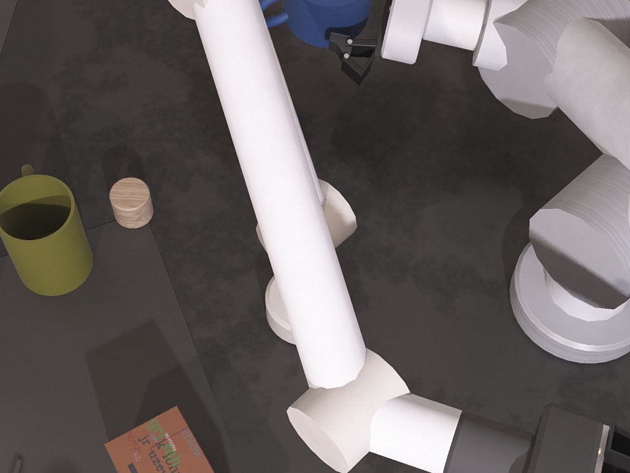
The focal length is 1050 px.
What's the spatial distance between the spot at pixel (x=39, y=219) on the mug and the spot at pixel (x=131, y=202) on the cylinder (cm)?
8.9 centimetres

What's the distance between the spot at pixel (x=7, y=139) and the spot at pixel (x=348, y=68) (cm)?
37.7 centimetres

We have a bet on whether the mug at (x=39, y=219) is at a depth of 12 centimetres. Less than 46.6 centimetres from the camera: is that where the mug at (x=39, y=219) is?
No

